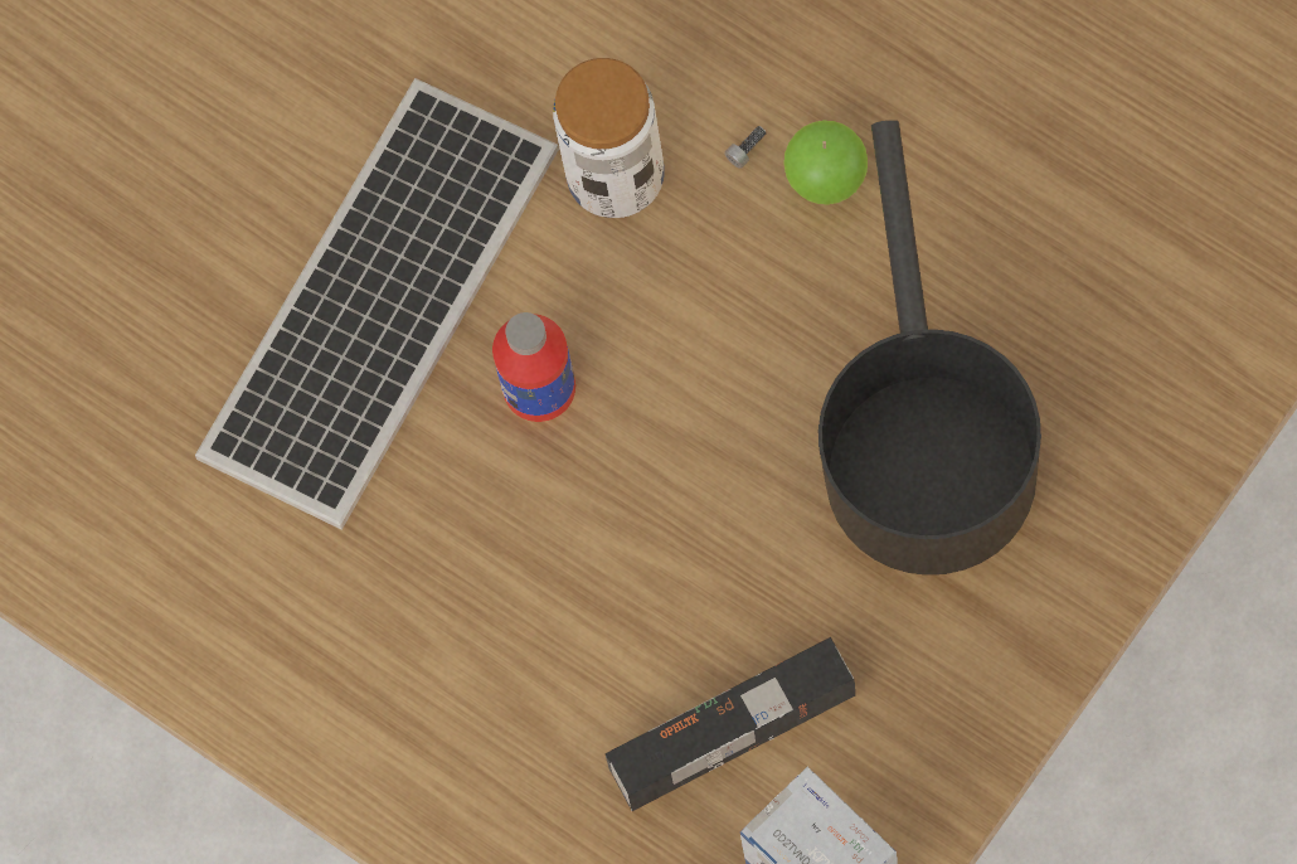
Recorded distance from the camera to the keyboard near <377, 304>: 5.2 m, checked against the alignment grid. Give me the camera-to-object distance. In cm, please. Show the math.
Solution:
Distance ≈ 520.0 cm (from the question)
Answer: 520.0 cm
